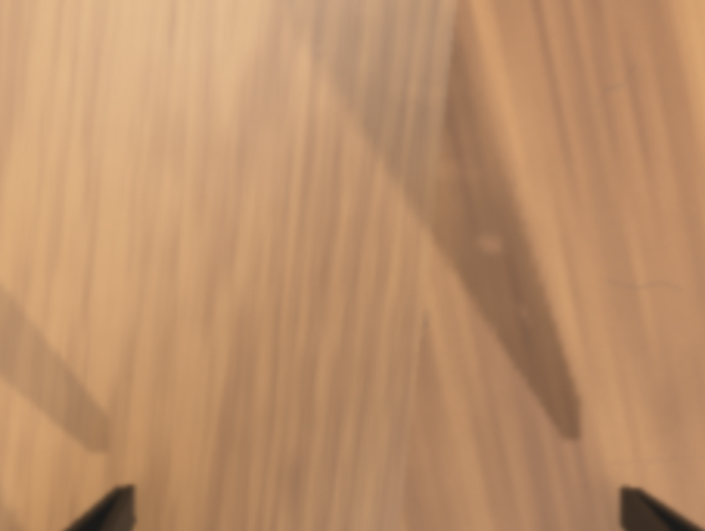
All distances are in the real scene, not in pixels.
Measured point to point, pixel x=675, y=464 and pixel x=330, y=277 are 6 centimeters apart.
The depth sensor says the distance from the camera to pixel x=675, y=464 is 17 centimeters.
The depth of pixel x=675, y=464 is 17 centimeters.
